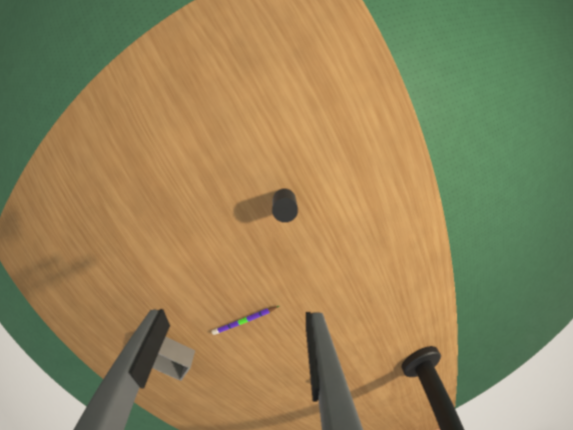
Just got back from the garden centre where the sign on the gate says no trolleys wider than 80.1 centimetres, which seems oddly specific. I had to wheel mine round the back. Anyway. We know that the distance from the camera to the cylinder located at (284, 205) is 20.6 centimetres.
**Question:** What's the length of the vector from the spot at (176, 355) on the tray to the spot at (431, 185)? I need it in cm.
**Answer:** 37.5 centimetres

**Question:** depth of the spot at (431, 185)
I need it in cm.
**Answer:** 23.3 centimetres.

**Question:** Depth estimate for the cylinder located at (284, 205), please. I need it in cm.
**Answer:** That's 20.6 centimetres.

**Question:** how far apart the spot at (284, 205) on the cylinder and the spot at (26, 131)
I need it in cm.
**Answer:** 158.2 centimetres

